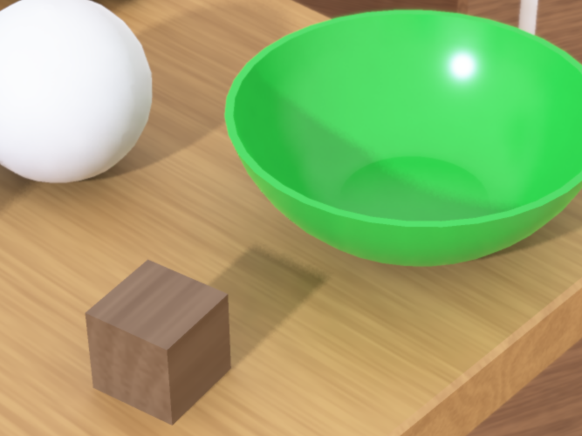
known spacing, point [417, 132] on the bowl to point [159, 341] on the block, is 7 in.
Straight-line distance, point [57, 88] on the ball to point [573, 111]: 7 in.
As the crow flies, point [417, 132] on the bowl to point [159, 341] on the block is 7 in.
